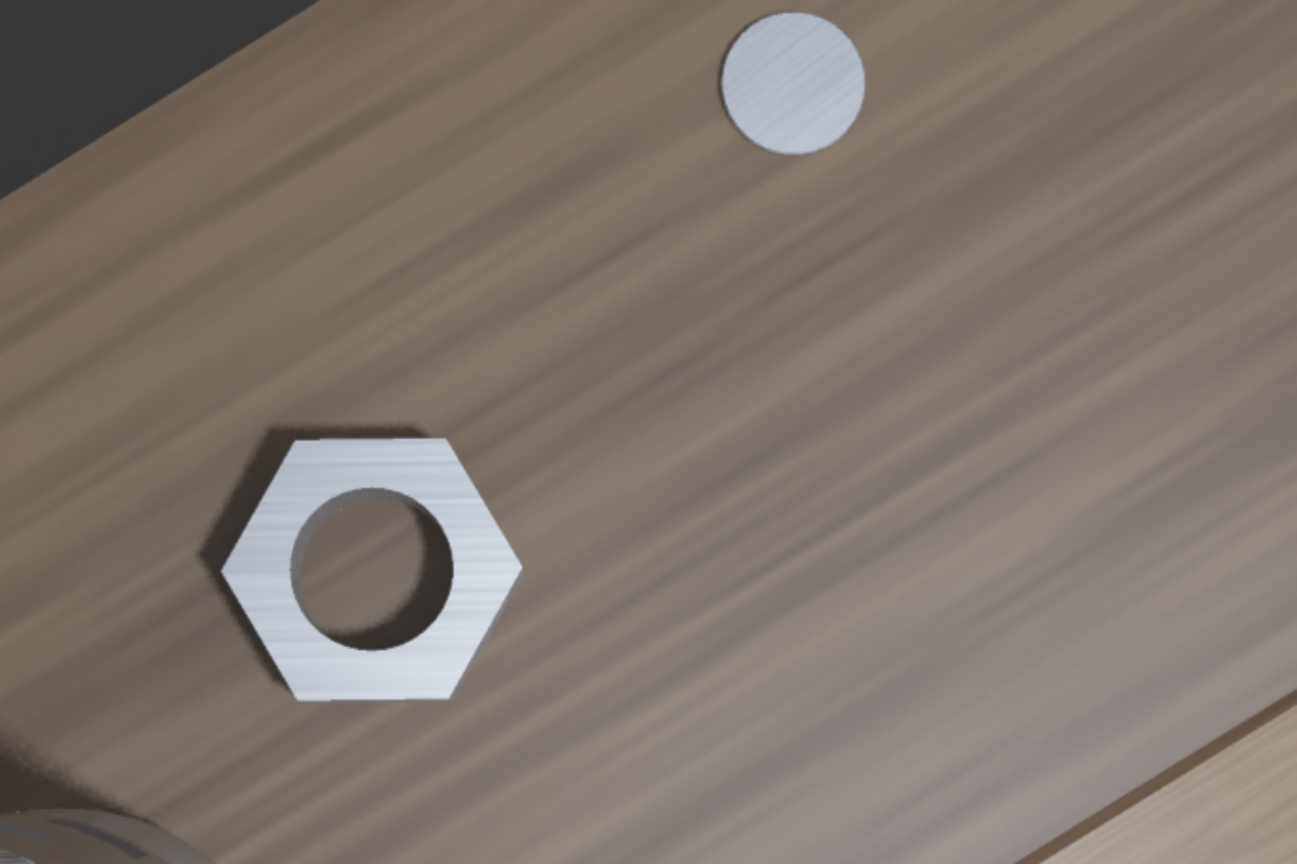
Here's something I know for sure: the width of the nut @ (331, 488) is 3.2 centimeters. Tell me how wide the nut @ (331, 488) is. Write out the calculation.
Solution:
Physical size ≈ 3.2 cm, as given
No estimate is needed, so the answer is 3.2 cm.
